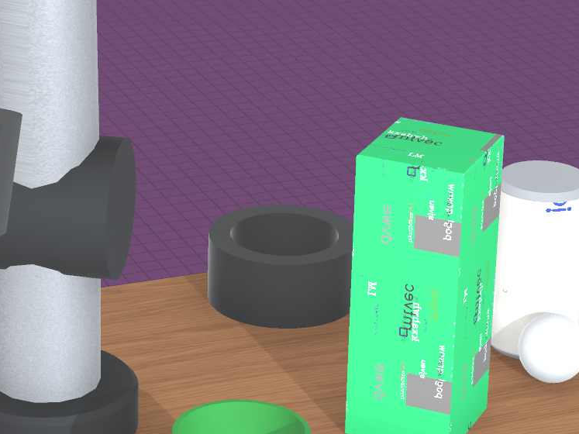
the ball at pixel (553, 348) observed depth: 1.69m.
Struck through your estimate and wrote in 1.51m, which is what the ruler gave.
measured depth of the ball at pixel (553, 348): 1.51m.
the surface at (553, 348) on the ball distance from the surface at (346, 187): 2.27m.
